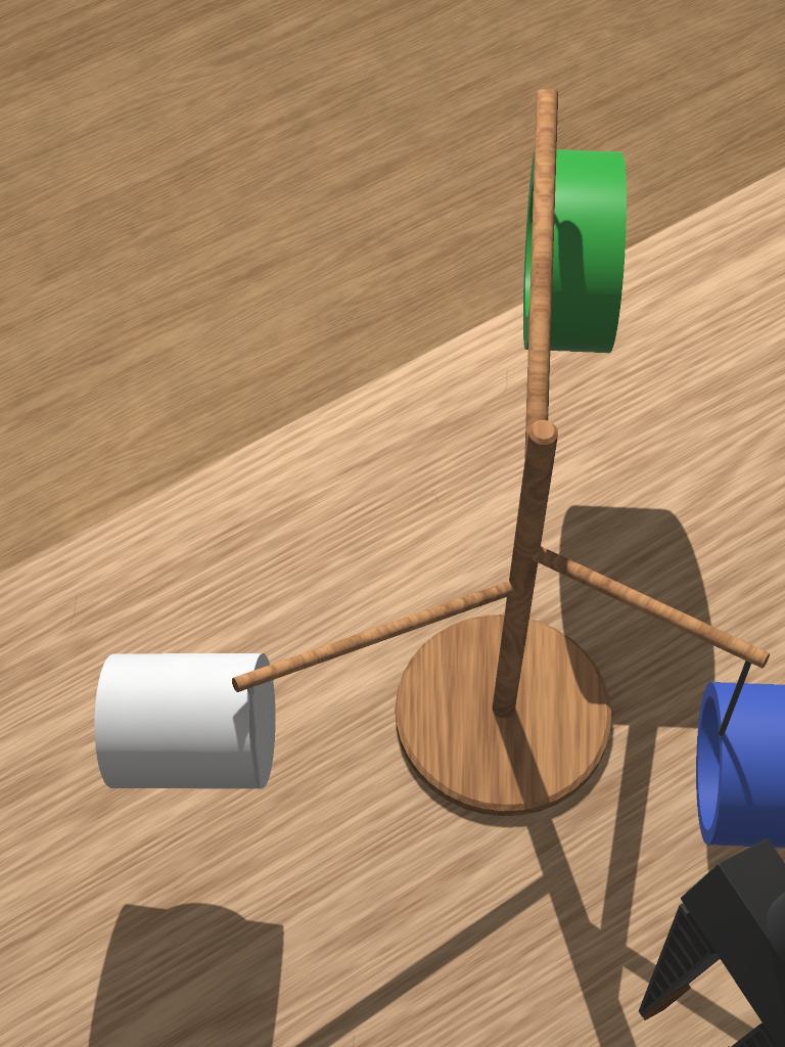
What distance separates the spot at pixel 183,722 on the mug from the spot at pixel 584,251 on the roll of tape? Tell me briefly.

Looks like 32.9 cm.

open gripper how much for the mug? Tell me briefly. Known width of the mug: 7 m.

I think there's been a mix-up: it looks like 7 cm, not 7 m.

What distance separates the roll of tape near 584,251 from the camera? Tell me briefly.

Its depth is about 103.2 cm.

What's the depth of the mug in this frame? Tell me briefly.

I'd say 99.3 cm.

